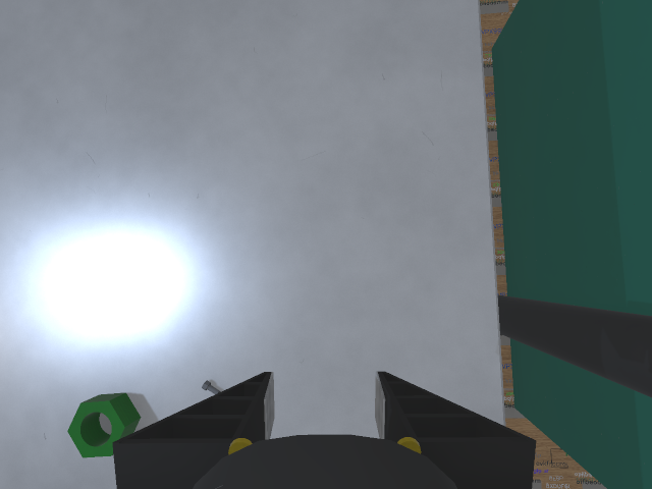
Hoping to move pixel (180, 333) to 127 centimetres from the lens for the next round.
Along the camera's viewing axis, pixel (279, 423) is 29 centimetres out.
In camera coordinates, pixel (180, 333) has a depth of 30 centimetres.
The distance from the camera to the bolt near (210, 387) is 29 centimetres.
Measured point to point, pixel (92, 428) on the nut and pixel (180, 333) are 9 centimetres apart.
